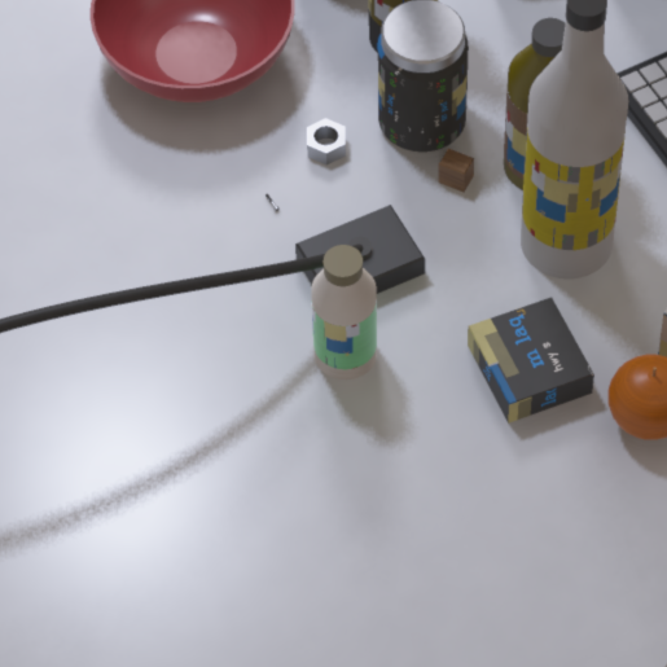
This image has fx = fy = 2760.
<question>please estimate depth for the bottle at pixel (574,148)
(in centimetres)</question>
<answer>210 centimeters</answer>
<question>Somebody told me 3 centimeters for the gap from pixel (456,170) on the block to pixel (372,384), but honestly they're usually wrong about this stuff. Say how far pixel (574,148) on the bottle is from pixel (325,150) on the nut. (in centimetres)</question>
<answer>28 centimeters</answer>
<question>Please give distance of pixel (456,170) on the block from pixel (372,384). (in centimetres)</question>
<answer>21 centimeters</answer>
